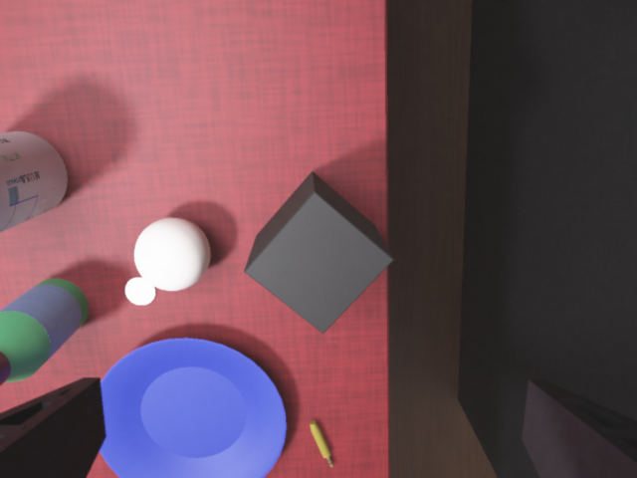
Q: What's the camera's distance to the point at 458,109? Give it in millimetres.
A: 1111
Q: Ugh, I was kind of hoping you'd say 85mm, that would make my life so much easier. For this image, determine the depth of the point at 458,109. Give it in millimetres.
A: 1111
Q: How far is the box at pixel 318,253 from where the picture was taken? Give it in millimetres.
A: 327
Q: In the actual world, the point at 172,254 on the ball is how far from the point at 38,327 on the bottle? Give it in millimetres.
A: 108
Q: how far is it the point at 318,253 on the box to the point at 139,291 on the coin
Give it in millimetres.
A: 184
